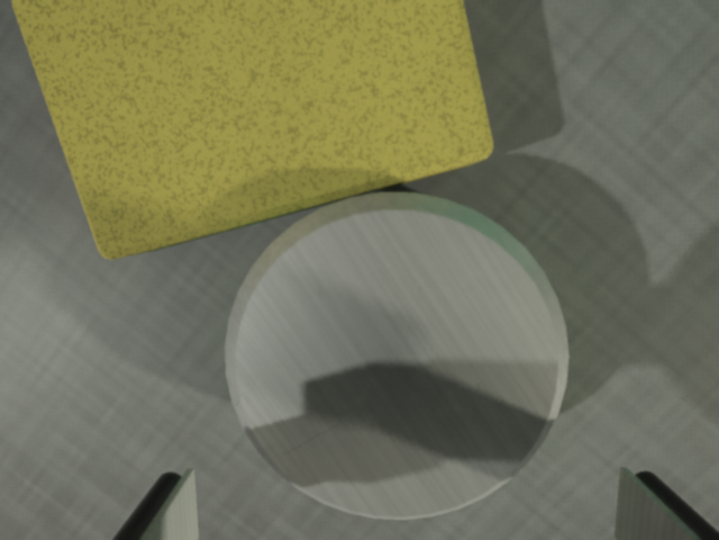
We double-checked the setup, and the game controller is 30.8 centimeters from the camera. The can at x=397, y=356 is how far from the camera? 10.1 centimeters
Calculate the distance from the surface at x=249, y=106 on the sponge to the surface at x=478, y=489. 11 centimeters
